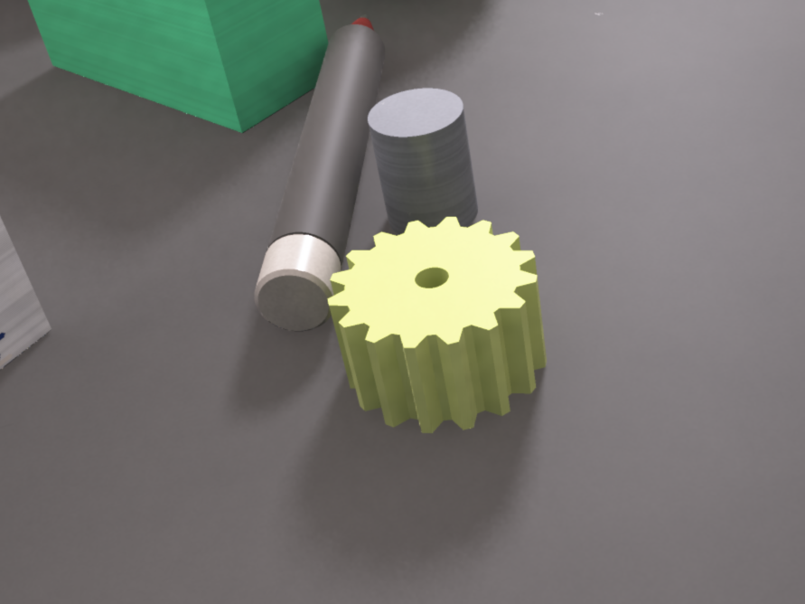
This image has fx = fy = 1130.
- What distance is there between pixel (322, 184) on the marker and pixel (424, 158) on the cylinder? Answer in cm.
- 3cm
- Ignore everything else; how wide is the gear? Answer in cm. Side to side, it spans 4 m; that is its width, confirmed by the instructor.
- I think there's been a mix-up: it looks like 4cm, not 4 m.
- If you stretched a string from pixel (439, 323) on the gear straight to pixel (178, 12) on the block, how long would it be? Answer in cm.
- 15cm
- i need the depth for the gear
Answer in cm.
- 22cm
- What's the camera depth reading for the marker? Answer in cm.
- 27cm
